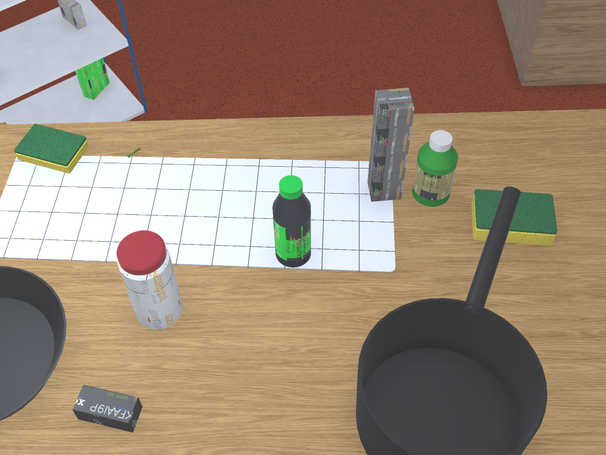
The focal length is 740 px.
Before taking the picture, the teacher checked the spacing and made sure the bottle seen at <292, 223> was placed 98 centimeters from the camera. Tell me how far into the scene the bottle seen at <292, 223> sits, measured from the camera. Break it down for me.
Distance ≈ 98.0 cm (your figure)
No estimate is needed, so the answer is 98.0 cm.
